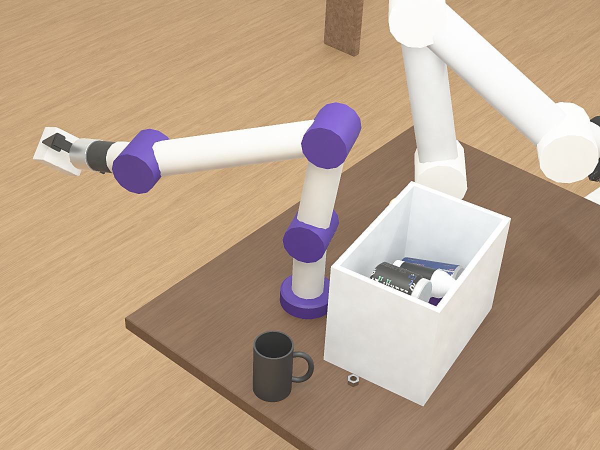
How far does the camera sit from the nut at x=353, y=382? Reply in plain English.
It's 1.75 meters away.

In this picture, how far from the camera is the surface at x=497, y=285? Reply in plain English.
1.99 meters from the camera.

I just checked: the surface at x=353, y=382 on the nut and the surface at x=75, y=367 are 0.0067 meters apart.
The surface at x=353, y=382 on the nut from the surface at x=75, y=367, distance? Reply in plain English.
About 1.24 meters, going by the photo. Is 0.0067 meters a typo?

